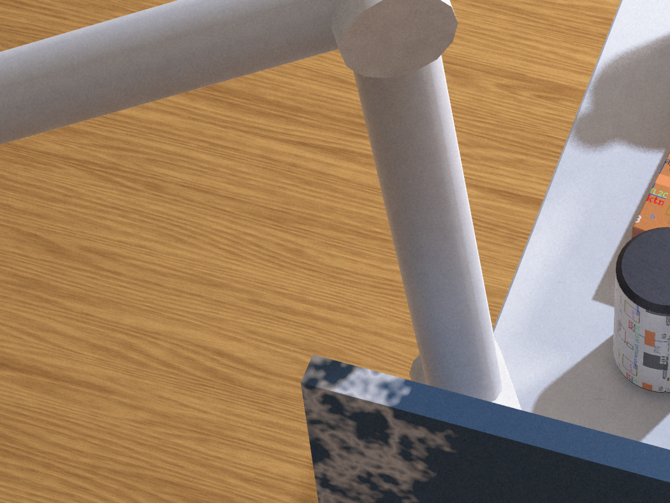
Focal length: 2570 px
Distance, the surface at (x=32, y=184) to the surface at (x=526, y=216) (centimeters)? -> About 55 cm
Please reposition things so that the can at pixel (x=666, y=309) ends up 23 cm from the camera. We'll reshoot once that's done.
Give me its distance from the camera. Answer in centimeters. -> About 177 cm
